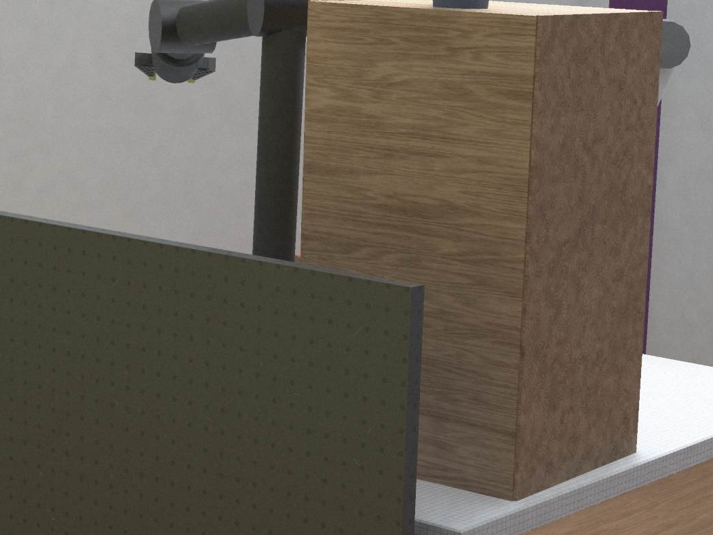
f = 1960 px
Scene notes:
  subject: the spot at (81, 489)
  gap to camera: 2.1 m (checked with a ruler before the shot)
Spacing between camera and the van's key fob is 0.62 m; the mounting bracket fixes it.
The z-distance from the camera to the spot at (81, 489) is 2.1 m.
